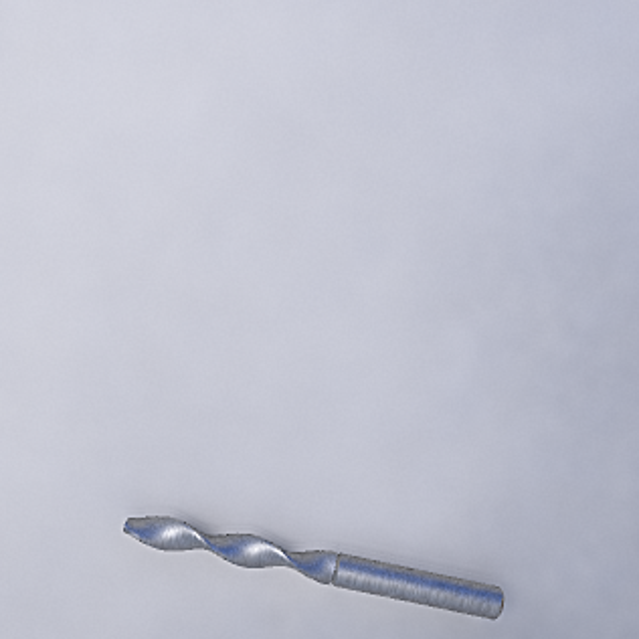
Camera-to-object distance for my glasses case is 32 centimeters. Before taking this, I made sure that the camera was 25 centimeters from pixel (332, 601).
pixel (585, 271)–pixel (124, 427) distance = 13.6 centimeters
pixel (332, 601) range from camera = 25 centimeters
